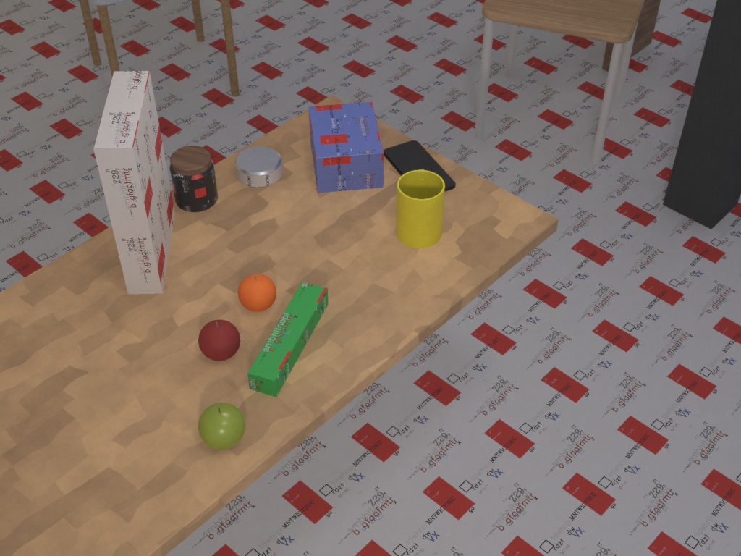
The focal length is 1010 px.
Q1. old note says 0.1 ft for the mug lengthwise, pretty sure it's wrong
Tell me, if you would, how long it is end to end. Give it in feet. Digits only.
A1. 0.4

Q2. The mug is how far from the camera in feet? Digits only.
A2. 5.4

